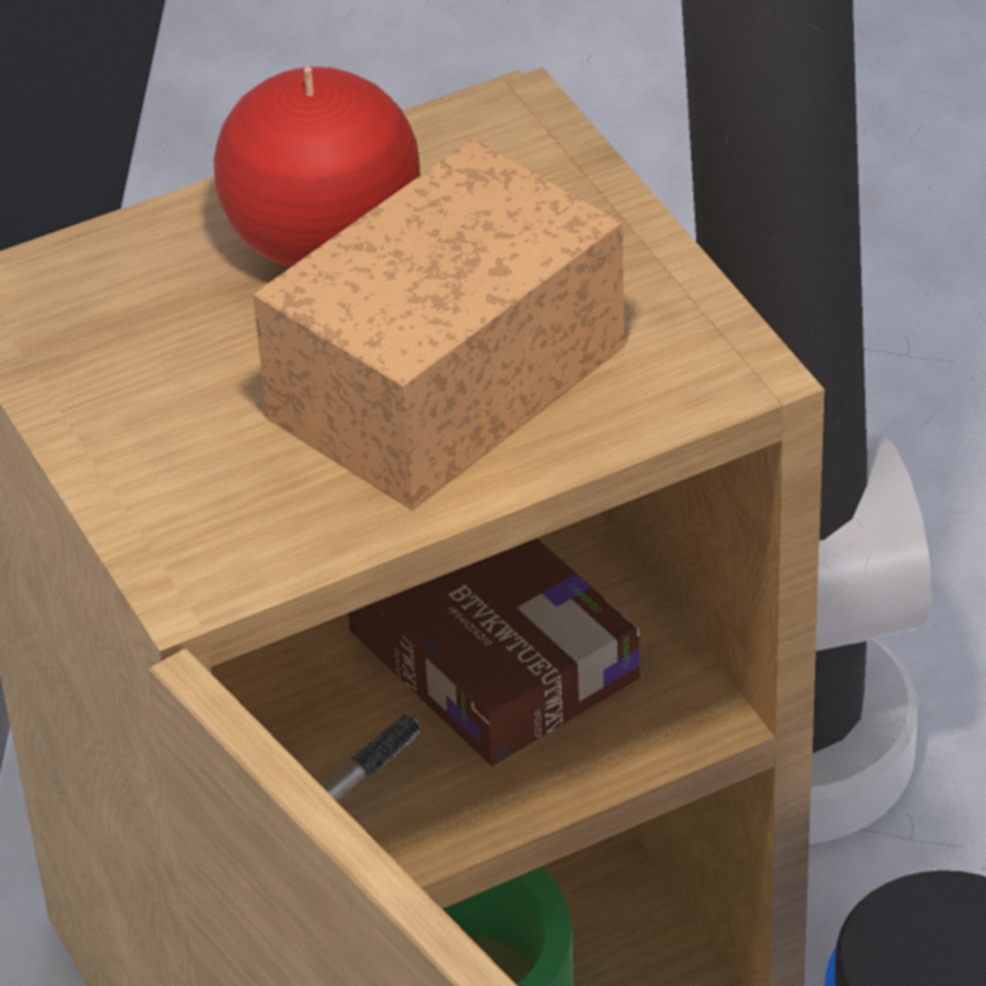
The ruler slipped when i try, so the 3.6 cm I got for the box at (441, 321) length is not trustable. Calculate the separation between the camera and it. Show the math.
Real size: about 12.2 cm
Endpoints: (292, 433), (588, 204)
Size in pixels = sqrt((588 - 292)^2 + (433 - 204)^2) = 374 px
Focal length: about 3770 px
Distance from the camera = focal length * real size / size in pixels = 3770 * 12.2 / 374 = 123.0 cm
